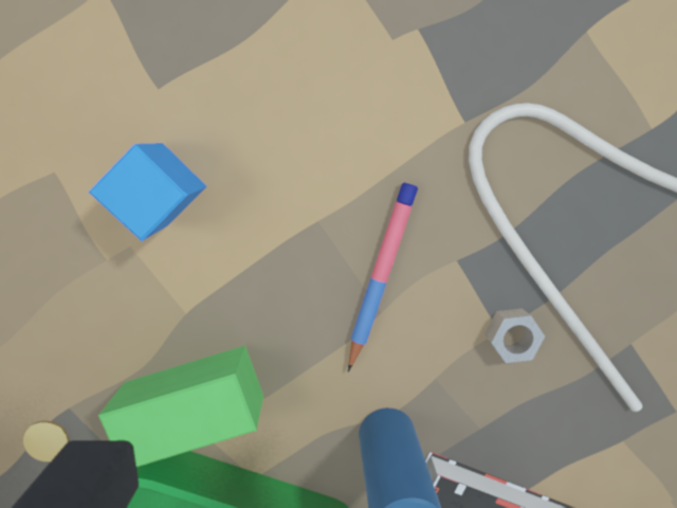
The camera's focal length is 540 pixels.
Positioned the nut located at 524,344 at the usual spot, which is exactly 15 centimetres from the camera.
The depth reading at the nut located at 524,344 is 15 centimetres.
